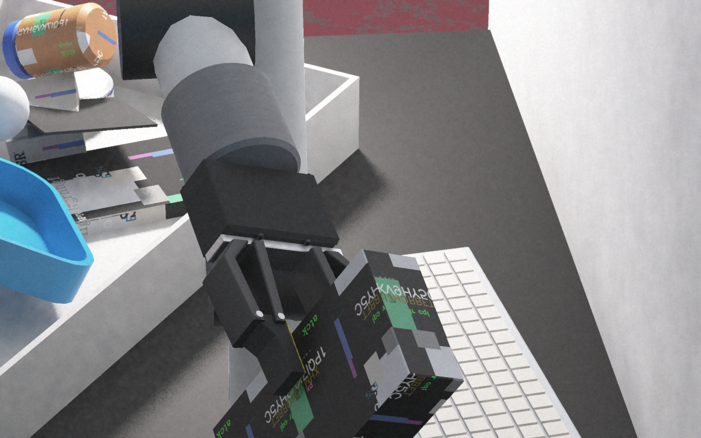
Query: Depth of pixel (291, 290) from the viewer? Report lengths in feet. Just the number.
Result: 5.5
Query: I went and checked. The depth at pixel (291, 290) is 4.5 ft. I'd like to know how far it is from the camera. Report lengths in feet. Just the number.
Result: 4.5
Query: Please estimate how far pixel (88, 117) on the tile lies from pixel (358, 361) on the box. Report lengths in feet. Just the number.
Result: 2.5
